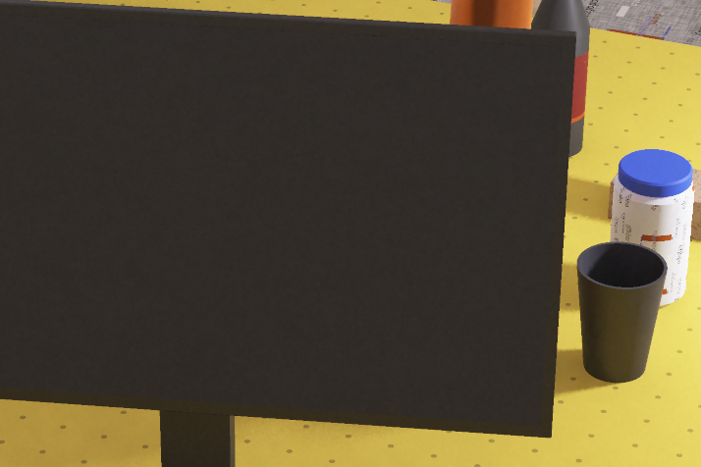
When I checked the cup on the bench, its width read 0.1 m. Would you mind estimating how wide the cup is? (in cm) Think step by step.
Physical size ≈ 10.0 cm (given)
So the width is 10.0 cm.
